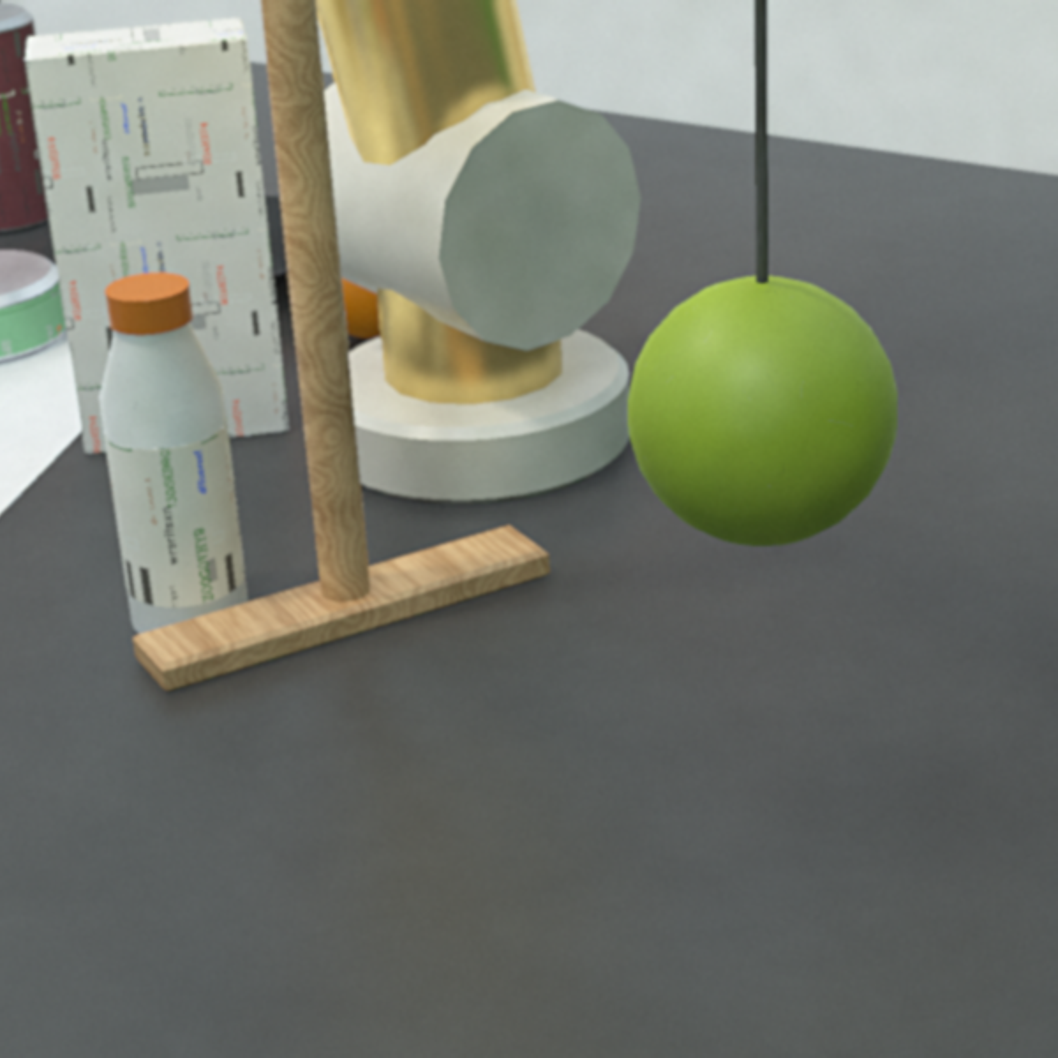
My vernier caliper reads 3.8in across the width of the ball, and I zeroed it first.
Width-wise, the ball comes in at 3.8in.
